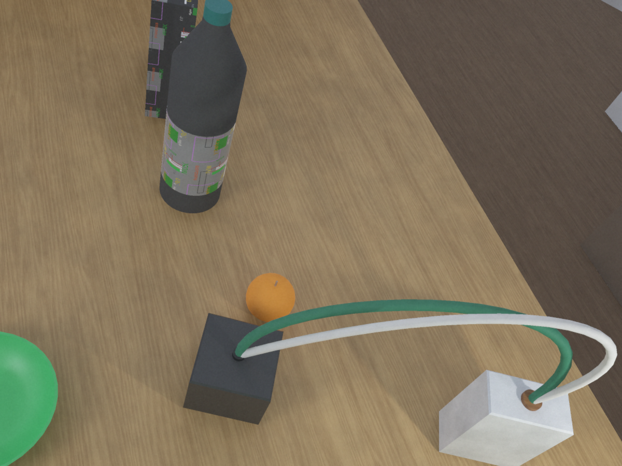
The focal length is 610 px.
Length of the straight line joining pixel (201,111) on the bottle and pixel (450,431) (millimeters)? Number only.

483

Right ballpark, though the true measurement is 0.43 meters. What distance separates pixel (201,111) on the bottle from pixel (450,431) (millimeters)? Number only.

430

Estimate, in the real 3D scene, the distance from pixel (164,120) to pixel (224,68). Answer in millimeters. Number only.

275

